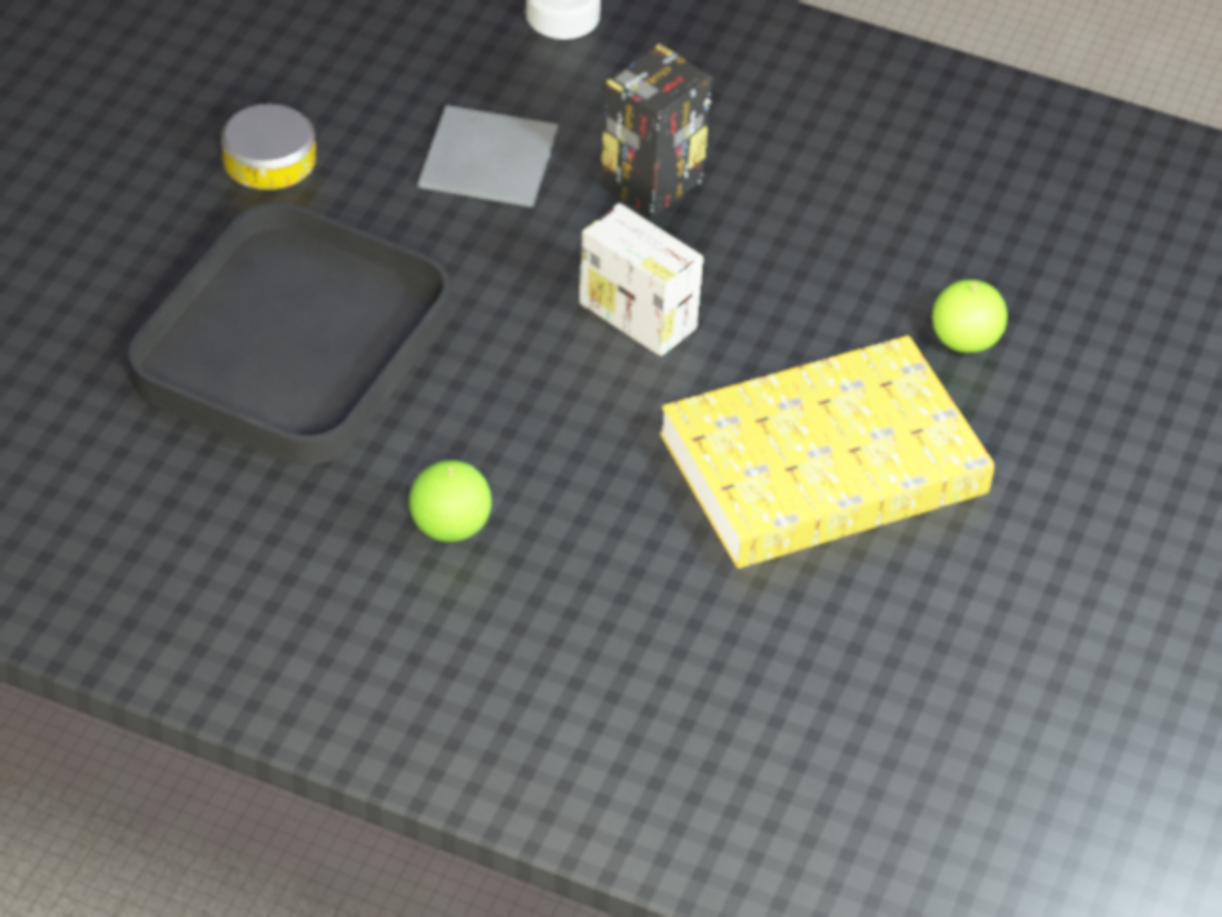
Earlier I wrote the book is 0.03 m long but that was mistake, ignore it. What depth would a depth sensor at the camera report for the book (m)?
Estimated at 2.62 m.
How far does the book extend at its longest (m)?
My estimate is 0.24 m.
